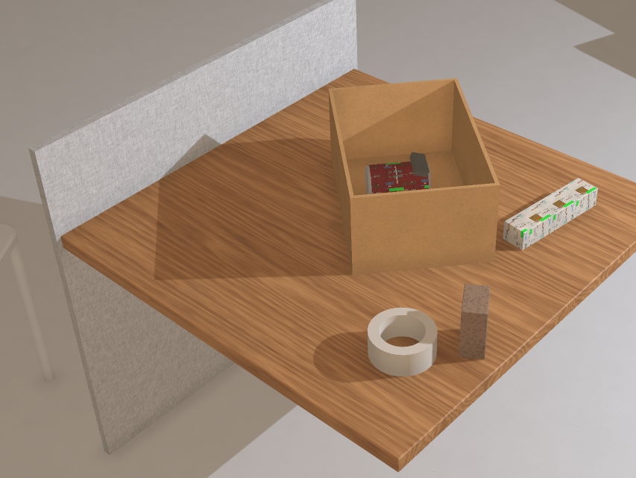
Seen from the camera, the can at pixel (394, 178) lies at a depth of 2.03 m.
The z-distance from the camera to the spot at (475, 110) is 3.53 m.
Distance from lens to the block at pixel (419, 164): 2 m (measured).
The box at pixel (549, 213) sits 1.92 m from the camera.
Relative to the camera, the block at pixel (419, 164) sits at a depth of 2 m.
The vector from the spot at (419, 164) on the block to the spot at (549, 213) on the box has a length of 0.26 m.
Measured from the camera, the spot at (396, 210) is 1.79 m away.
